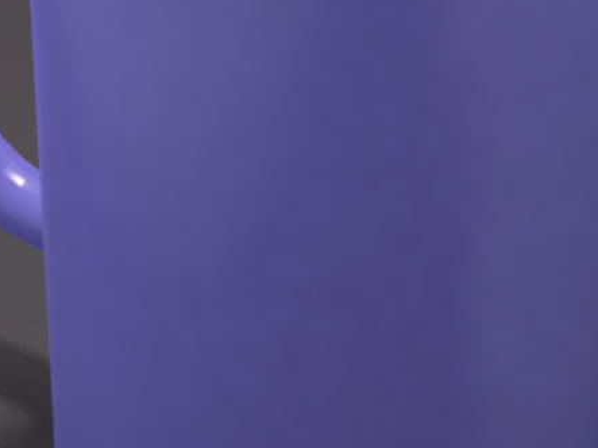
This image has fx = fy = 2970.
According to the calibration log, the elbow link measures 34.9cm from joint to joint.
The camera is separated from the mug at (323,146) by 32.3cm.
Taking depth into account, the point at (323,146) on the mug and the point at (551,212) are 3.1cm apart.
